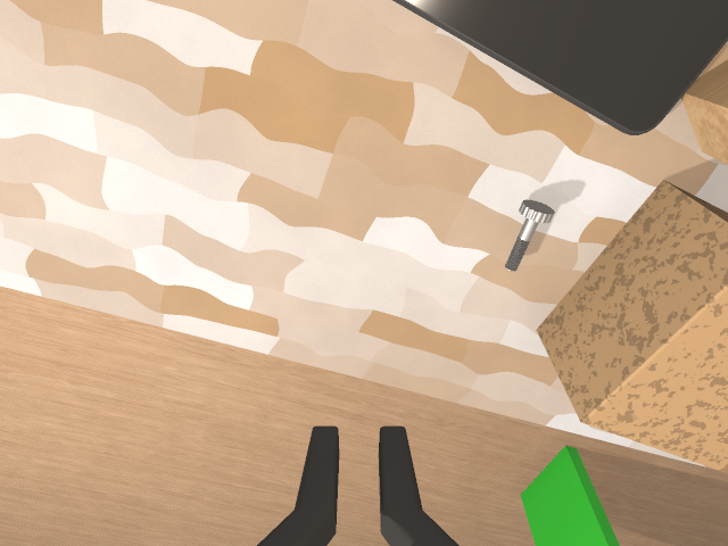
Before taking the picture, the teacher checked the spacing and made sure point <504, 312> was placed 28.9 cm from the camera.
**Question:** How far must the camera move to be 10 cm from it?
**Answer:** 18.9 cm

